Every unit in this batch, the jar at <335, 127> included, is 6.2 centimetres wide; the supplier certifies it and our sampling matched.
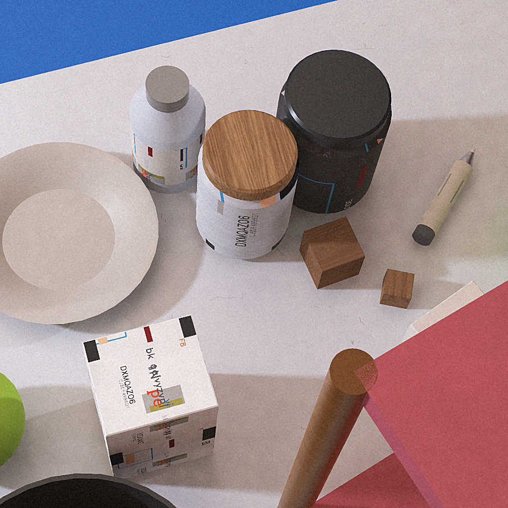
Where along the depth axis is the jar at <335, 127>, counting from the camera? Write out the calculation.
True size = 6.2 cm, as given
Edges: (285, 124), (384, 140)
Size in the image = √((384 − 285)² + (140 − 124)²) = 100 px
Focal length ≈ 1180 px
Depth = focal length × true size ÷ size in the image = 1180 × 6.2 ÷ 100 = 73.2 cm
